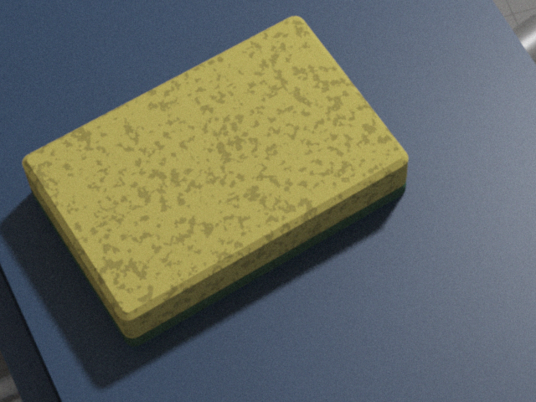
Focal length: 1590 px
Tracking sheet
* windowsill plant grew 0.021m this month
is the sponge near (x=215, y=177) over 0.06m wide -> Yes.
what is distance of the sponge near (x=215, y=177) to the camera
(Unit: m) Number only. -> 0.543
